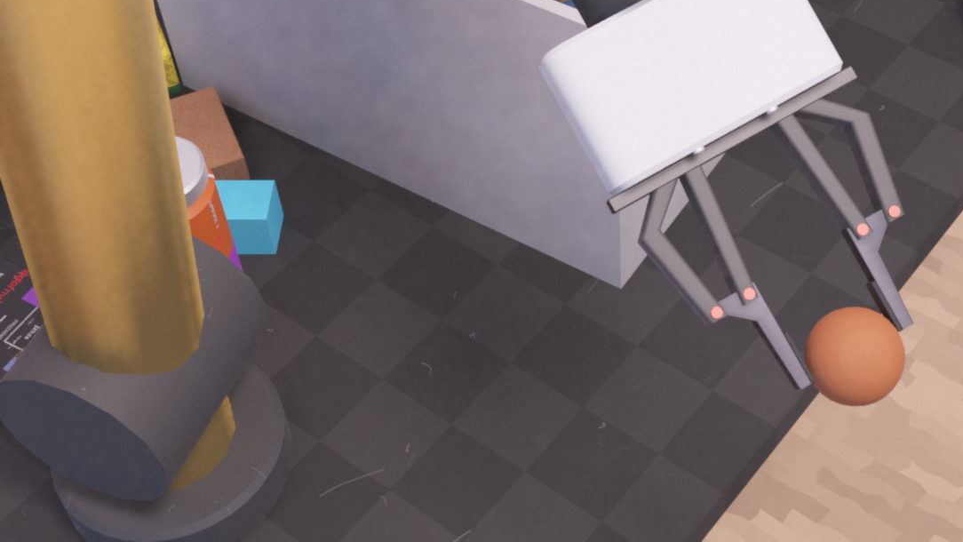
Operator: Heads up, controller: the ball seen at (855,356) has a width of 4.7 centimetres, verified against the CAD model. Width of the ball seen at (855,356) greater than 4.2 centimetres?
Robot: yes
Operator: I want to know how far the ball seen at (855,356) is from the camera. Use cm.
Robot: 73.7 centimetres
